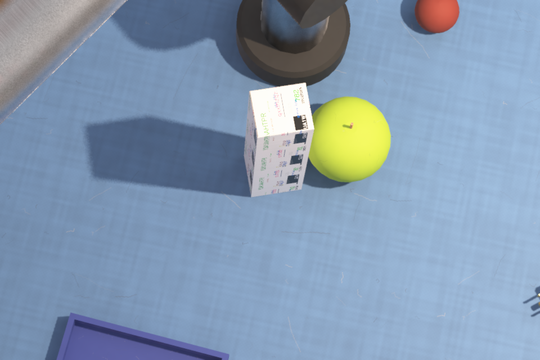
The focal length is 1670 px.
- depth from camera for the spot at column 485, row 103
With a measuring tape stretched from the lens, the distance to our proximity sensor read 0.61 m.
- 1.49 m
